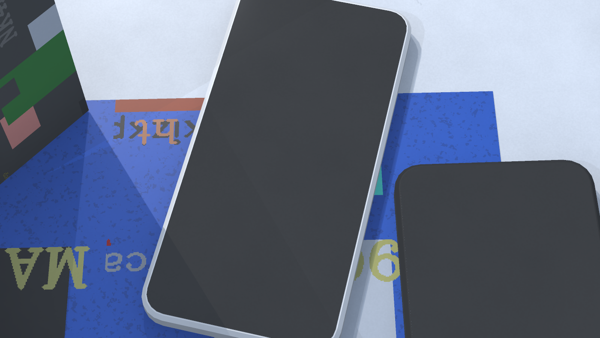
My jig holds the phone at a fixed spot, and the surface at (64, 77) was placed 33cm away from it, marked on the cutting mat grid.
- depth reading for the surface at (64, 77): 33cm
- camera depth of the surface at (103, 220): 33.4cm
